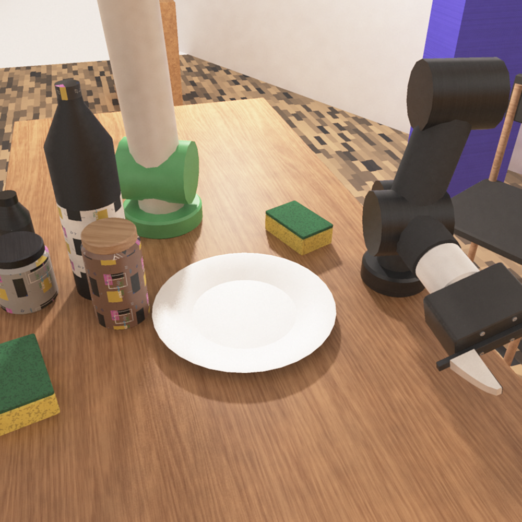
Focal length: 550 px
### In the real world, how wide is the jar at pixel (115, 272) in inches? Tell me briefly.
Looks like 2.9 inches.

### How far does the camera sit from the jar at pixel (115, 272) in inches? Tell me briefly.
The camera is 28 inches from the jar at pixel (115, 272).

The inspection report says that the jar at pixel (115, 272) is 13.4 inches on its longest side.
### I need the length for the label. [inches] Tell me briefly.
13.4 inches end to end.

